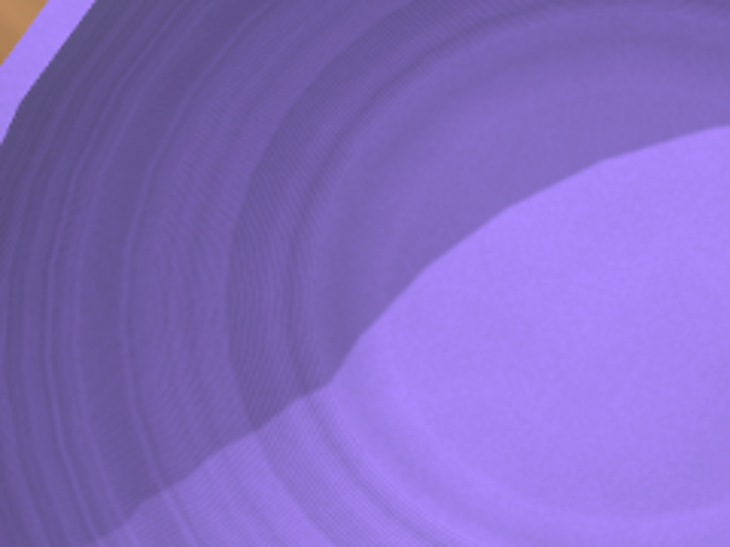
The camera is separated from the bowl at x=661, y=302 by 176 mm.
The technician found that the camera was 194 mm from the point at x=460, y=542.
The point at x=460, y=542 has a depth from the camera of 194 mm.
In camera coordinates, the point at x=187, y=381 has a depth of 178 mm.
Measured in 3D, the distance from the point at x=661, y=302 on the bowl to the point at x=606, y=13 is 35 mm.
